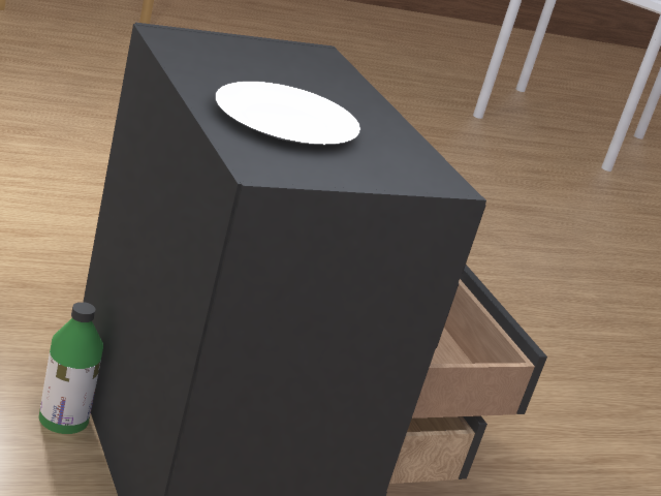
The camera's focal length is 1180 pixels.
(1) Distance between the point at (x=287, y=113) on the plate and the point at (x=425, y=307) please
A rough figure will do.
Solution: 0.3 meters
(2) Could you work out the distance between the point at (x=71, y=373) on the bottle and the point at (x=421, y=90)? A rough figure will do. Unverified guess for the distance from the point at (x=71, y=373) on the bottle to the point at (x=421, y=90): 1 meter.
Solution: 2 meters
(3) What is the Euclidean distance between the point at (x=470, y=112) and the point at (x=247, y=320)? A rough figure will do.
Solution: 2.1 meters
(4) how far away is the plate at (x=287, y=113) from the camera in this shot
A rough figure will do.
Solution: 1.4 meters
